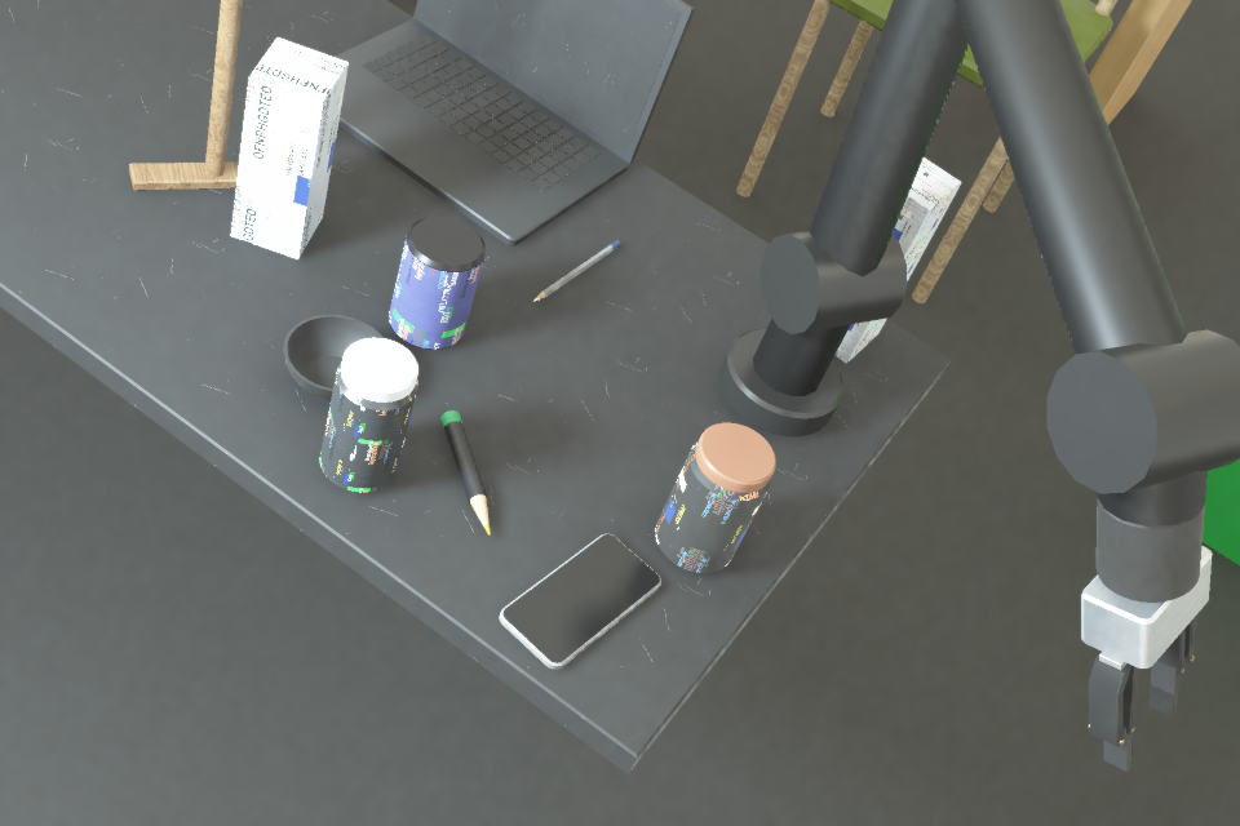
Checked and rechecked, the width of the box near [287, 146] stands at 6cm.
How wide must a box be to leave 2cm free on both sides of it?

10cm

